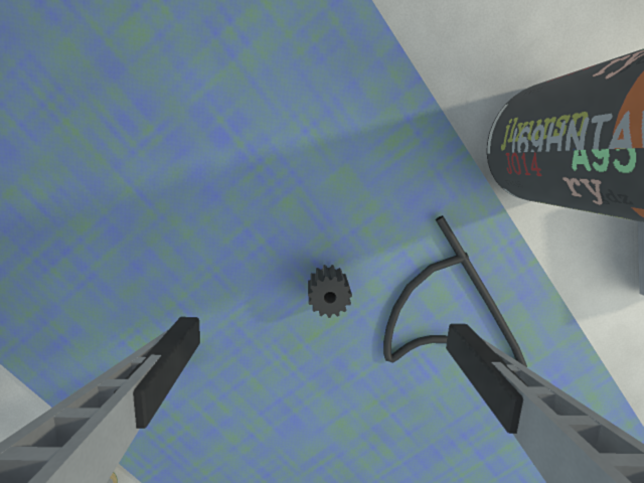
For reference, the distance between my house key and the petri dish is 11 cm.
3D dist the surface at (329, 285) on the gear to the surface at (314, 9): 11.8 cm.
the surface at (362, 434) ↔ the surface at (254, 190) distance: 15 cm.
